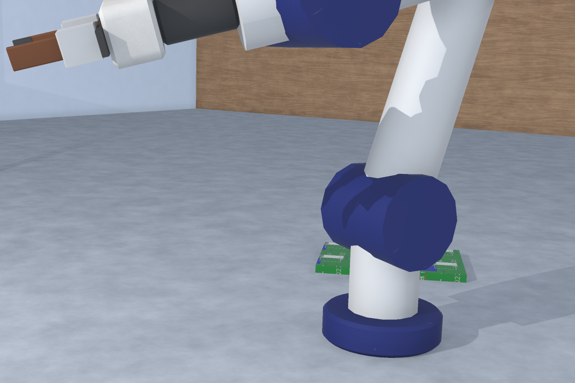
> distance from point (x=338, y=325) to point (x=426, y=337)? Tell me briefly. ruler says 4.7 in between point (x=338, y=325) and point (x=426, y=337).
The 3D distance between point (x=338, y=325) and point (x=426, y=337) comes to 4.7 in.
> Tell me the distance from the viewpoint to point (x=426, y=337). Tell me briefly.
The camera is separated from point (x=426, y=337) by 41 in.
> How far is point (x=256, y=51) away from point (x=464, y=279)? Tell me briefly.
The vector from point (x=256, y=51) to point (x=464, y=279) has a length of 165.5 in.
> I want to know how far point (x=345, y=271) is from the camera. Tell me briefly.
The depth of point (x=345, y=271) is 56.1 in.
